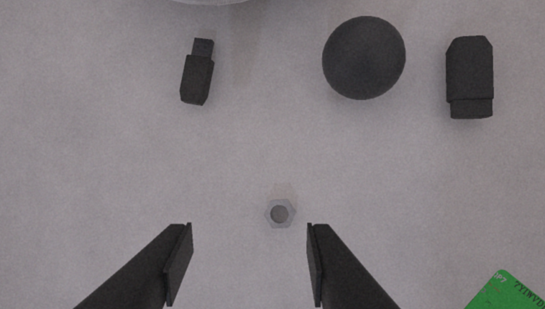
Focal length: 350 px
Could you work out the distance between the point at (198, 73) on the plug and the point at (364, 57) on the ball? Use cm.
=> Straight line: 10.1 cm.
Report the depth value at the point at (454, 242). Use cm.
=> The depth is 19.1 cm.
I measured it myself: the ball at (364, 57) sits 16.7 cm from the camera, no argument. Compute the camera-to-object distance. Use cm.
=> You said it's 16.7 cm.
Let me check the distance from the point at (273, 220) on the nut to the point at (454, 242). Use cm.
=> It comes to 10 cm.
